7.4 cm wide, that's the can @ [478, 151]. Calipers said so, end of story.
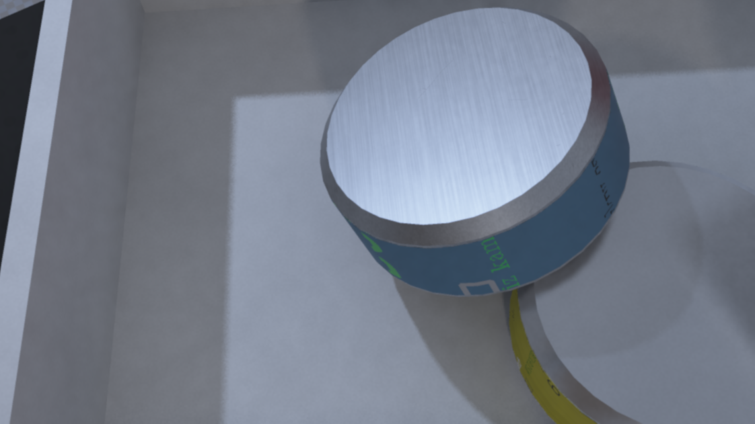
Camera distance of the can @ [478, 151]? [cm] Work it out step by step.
Physical size ≈ 7.4 cm (your figure)
Opposite edges: (345, 219), (612, 86)
Size in the image = √((612 − 345)² + (219 − 86)²) = 298 px
Focal length ≈ 950 px
Distance = focal length × physical size ÷ size in the image = 950 × 7.4 ÷ 298 = 23.6 cm
